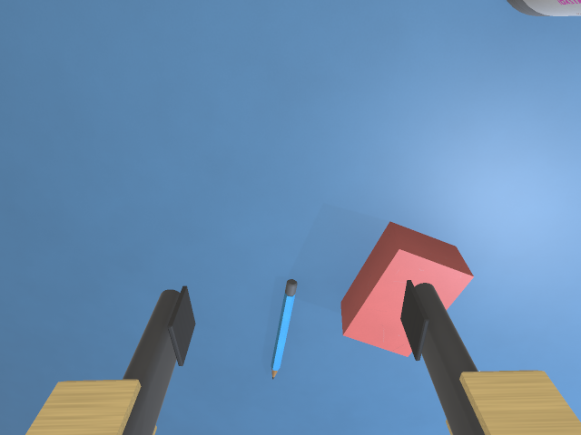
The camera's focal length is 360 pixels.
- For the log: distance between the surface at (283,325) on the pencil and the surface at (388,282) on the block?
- about 9.7 cm
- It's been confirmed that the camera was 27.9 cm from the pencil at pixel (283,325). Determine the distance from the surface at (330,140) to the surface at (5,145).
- about 20.9 cm
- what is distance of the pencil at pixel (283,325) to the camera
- 27.9 cm
